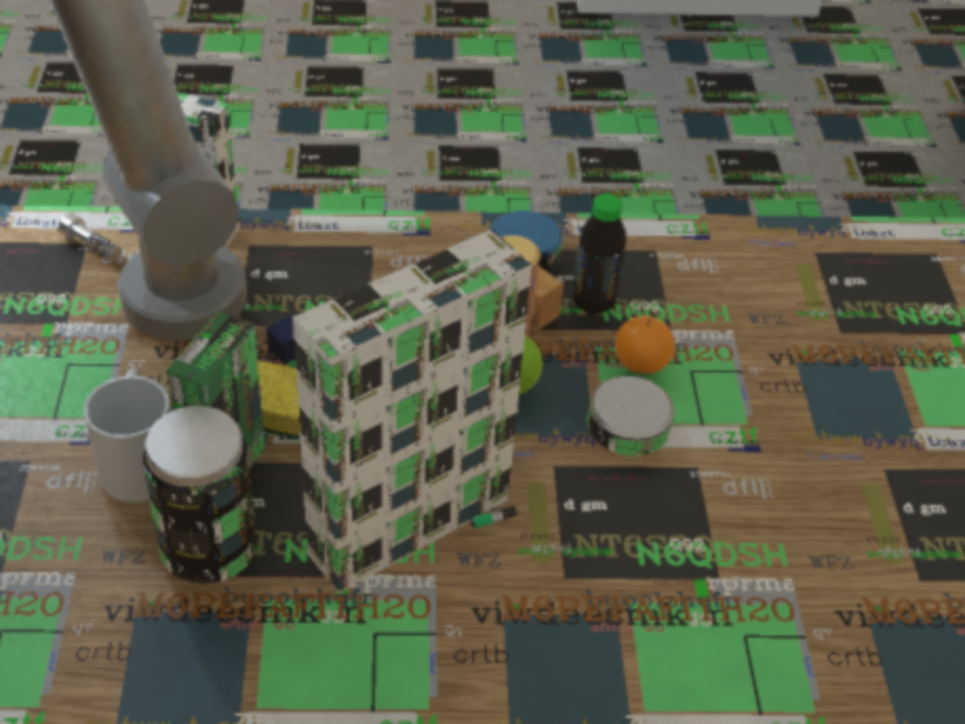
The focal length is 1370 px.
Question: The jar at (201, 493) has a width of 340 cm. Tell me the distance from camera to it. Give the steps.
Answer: 340 cm can't be right, so I'll go by the picture.
Real size ≈ 8.6 cm
Endpoints: (149, 500), (250, 489)
Apparent size = √((250 - 149)² + (500 - 489)²) = 102 px
Depth = focal length × real size / apparent size = 1370 × 8.6 / 102 = 115.5 cm
